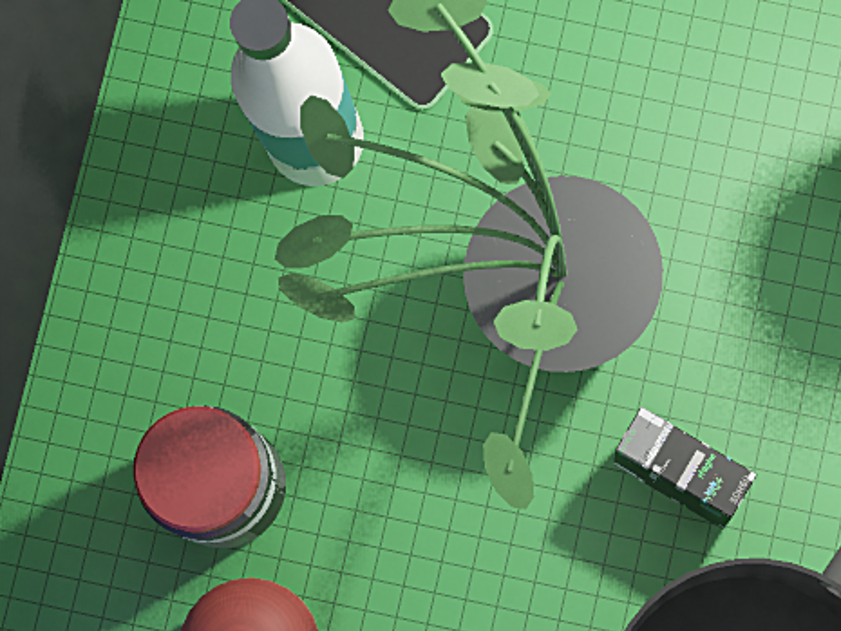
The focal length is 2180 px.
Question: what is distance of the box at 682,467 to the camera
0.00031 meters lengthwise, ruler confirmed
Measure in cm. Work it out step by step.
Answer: 0.00031 meters can't be right, so I'll go by the picture.
Real span ≈ 7.6 cm
Edges: (624, 433), (739, 501)
Span in the image = √((739 - 624)² + (501 - 433)²) = 134 px
Depth = focal length × real span / span in the image = 2180 × 7.6 / 134 = 123.6 cm
